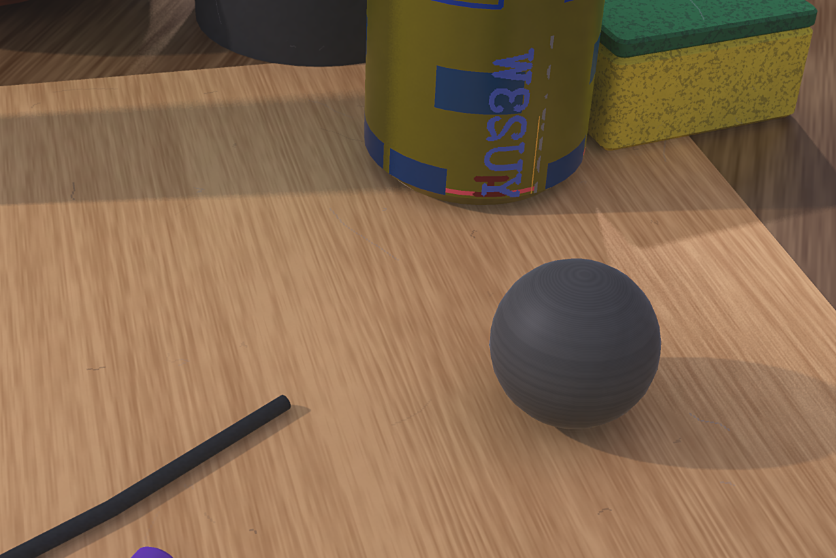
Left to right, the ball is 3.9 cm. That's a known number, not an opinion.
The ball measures 3.9 cm across.
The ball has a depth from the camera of 30.4 cm.
